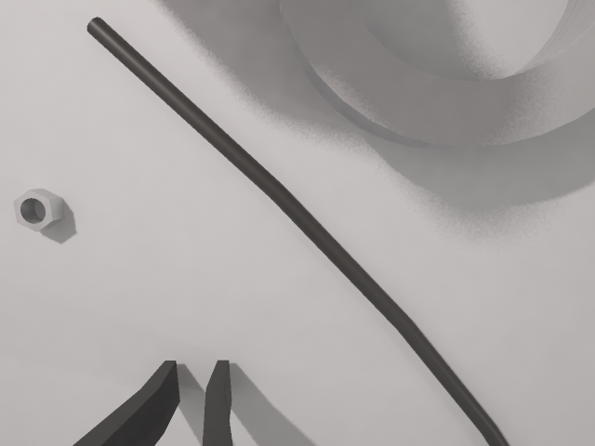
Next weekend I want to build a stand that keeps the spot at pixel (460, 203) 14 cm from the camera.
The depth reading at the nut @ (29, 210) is 13.4 cm.
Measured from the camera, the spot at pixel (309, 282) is 13.7 cm away.
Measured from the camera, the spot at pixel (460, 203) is 13 cm away.
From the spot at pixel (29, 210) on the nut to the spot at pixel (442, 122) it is 14 cm.
